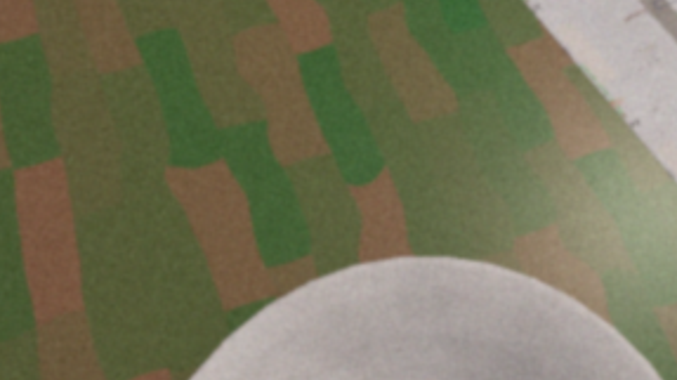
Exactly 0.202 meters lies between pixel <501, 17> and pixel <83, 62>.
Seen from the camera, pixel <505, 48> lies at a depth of 0.307 meters.
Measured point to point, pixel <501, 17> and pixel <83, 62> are 0.202 meters apart.
